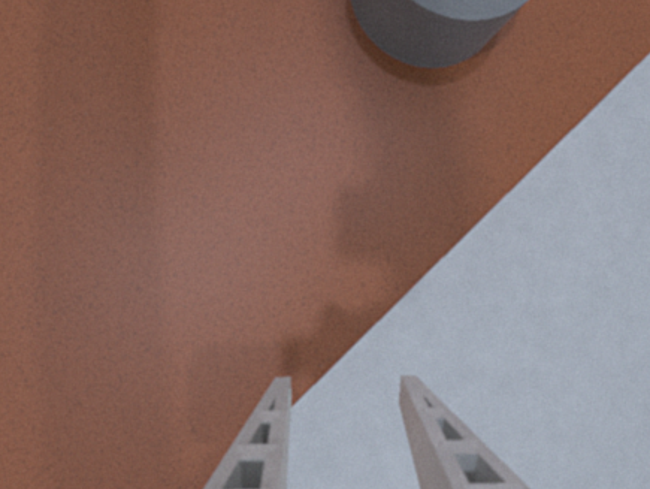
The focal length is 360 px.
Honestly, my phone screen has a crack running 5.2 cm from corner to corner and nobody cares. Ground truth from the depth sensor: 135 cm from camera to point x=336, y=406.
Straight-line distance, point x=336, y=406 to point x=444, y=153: 126 cm.
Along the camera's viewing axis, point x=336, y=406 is 135 cm out.
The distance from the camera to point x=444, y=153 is 28 cm.
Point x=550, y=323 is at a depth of 145 cm.
